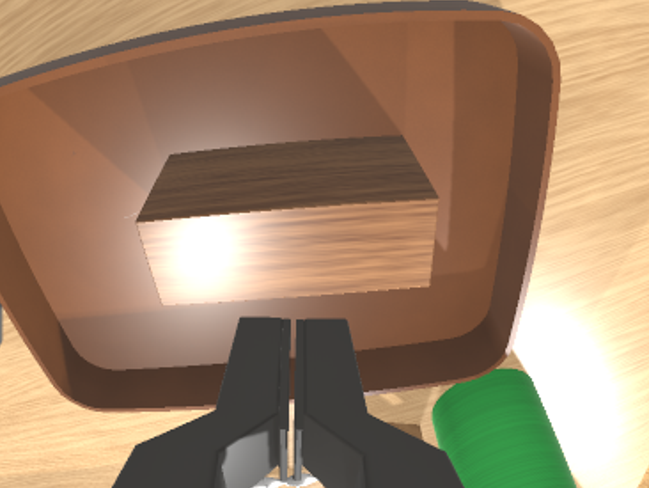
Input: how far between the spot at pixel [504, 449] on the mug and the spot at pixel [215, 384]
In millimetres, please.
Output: about 148 mm
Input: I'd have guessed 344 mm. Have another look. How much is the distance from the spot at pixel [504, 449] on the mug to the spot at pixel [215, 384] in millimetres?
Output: about 148 mm
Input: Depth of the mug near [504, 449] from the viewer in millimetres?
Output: about 210 mm
